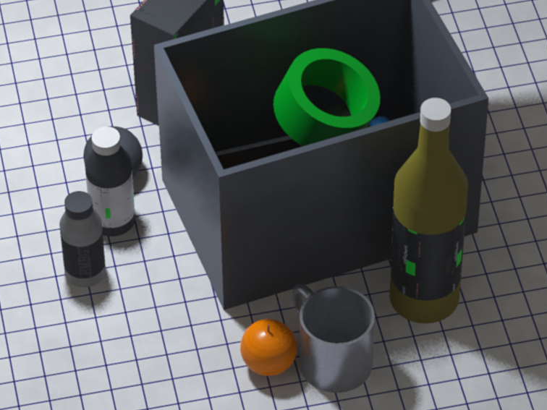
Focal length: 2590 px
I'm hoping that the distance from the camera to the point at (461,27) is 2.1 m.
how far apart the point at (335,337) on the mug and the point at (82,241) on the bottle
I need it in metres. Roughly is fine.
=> 0.3 m.
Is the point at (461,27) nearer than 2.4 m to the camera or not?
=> No.
